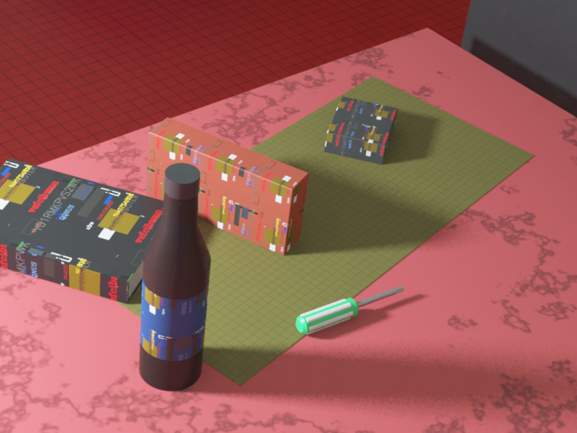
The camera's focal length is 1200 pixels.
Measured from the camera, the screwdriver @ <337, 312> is 1.212 metres away.
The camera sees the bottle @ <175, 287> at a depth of 1.048 metres.
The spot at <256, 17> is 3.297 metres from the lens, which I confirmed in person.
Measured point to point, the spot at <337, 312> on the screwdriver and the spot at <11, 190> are 0.379 metres apart.
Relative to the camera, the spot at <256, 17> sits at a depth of 3.297 metres.
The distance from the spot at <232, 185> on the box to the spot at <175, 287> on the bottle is 0.258 metres.
